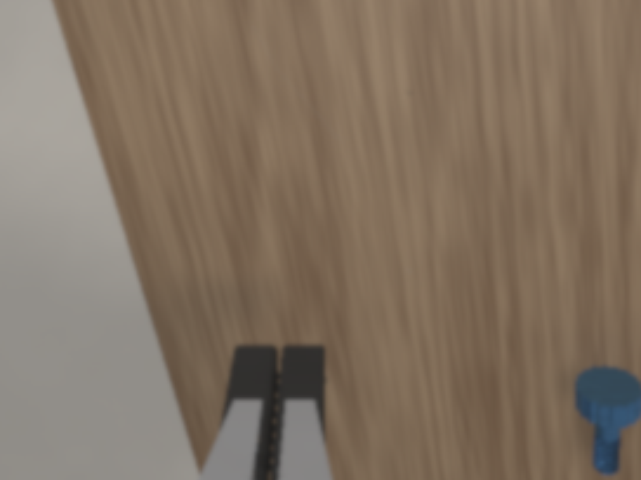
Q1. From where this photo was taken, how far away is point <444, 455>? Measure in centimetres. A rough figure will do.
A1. The distance between the lens and point <444, 455> is 20 cm.

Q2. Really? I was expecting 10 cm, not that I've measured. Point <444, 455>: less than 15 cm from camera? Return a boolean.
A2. False

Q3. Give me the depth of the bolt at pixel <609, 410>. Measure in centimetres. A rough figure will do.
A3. Seen from the camera, the bolt at pixel <609, 410> lies at a depth of 17 cm.

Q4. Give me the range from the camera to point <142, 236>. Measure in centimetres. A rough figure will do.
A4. Along the camera's viewing axis, point <142, 236> is 17 cm out.

